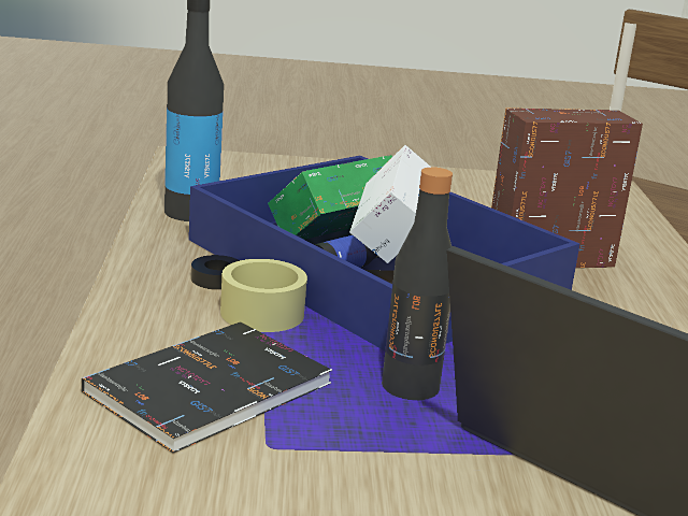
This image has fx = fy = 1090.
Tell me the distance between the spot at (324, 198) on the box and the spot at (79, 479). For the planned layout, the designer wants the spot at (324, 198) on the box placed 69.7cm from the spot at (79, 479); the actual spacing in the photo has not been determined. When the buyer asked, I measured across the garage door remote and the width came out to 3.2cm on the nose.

57.6cm

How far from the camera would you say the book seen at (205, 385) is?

105.3cm

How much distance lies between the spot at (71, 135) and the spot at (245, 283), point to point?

303.6cm

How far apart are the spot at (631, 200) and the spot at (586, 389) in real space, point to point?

92.1cm

